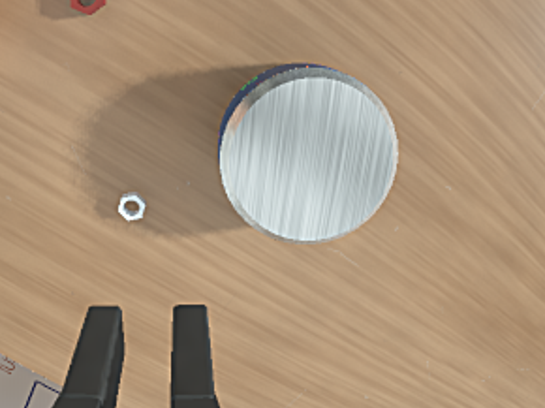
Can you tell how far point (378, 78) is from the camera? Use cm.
25.4cm
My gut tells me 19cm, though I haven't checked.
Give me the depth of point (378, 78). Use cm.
25.4cm
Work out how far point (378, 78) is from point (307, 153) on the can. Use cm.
6.5cm
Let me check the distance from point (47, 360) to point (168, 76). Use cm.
19.4cm
